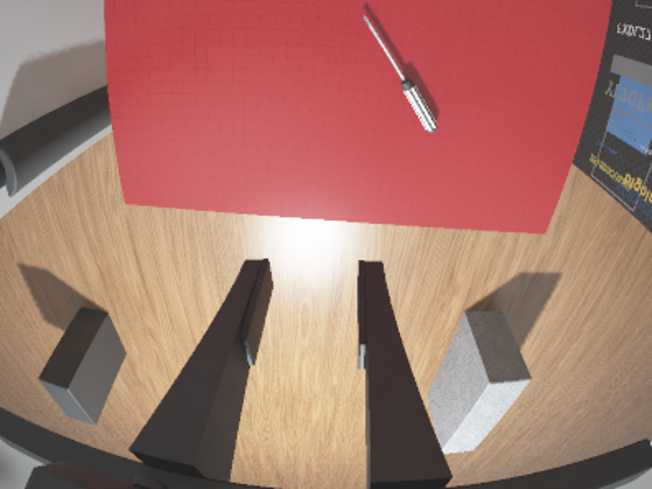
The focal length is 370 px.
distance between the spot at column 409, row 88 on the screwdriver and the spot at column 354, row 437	215.3 centimetres
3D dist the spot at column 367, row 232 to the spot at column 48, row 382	134.8 centimetres
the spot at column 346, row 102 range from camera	34.2 centimetres
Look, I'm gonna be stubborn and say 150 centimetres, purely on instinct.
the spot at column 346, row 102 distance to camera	34.2 centimetres
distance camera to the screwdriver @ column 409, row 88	31.9 centimetres
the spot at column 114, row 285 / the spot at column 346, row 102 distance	137.9 centimetres
